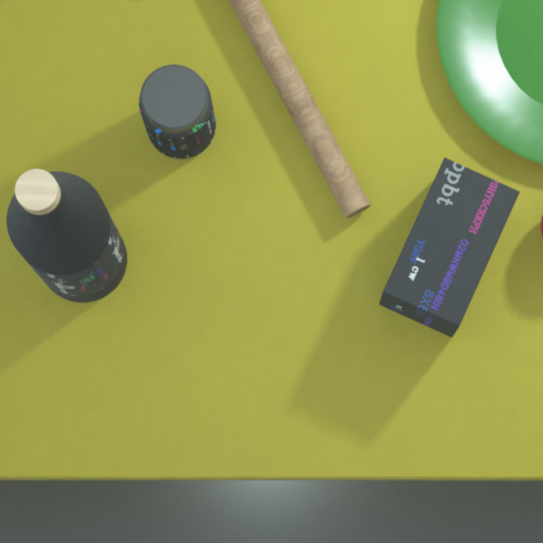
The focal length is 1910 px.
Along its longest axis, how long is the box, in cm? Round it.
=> 14 centimetres
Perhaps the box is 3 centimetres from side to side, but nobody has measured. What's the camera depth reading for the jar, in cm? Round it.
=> 157 centimetres
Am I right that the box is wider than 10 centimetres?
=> No
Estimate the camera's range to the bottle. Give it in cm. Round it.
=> 143 centimetres
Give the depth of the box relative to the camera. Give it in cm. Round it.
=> 160 centimetres
